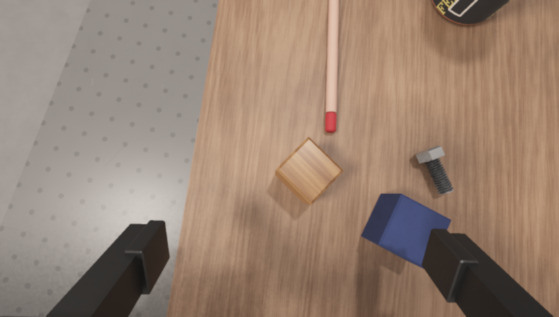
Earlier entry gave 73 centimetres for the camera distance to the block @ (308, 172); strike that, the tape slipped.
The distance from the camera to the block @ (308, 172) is 14 centimetres.
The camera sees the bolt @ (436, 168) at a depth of 18 centimetres.
